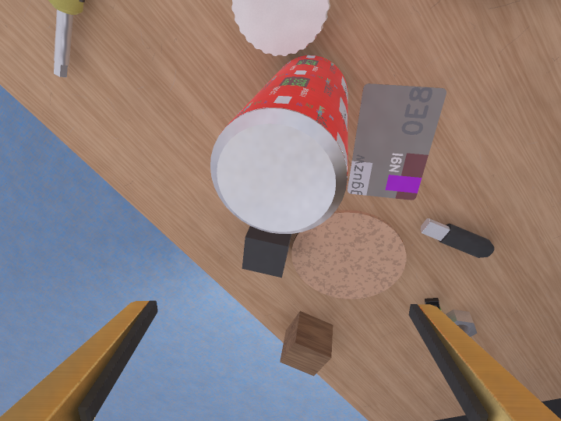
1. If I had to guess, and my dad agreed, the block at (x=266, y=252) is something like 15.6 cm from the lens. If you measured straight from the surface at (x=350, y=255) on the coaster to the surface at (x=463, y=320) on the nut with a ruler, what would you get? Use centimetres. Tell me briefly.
Around 12.4 cm.
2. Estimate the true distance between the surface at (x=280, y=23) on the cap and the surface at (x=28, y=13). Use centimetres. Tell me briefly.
About 18.9 cm.
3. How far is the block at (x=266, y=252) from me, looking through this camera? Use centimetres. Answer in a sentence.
The camera is 27.2 cm from the block at (x=266, y=252).
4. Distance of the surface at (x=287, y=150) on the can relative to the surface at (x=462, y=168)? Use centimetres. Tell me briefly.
Straight line: 18.5 cm.
